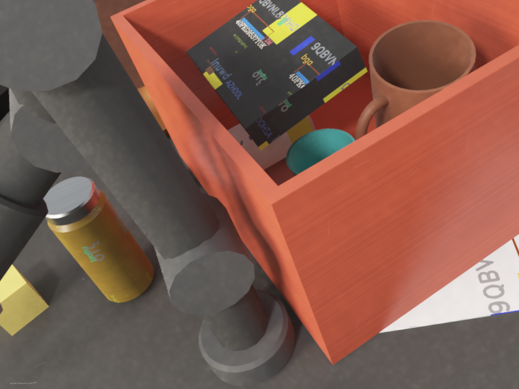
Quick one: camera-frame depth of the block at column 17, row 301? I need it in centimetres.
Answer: 61.5 centimetres
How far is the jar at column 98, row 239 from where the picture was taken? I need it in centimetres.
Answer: 55.4 centimetres
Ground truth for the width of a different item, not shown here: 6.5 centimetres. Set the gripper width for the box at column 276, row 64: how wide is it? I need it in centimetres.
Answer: 13.8 centimetres
